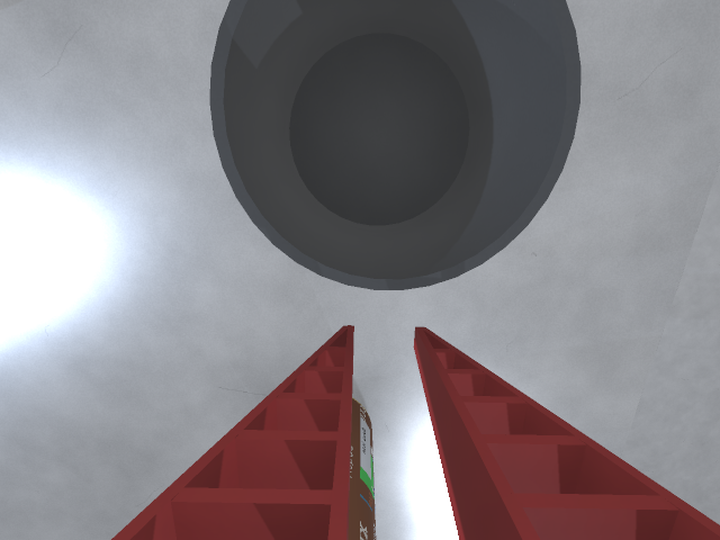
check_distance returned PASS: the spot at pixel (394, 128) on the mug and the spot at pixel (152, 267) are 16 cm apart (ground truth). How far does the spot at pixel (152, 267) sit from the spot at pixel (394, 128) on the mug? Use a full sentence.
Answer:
The distance from the spot at pixel (394, 128) on the mug to the spot at pixel (152, 267) is 16 cm.
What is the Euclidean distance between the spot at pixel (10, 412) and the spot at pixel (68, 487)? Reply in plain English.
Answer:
Straight-line distance, the spot at pixel (10, 412) to the spot at pixel (68, 487): 7.2 cm.
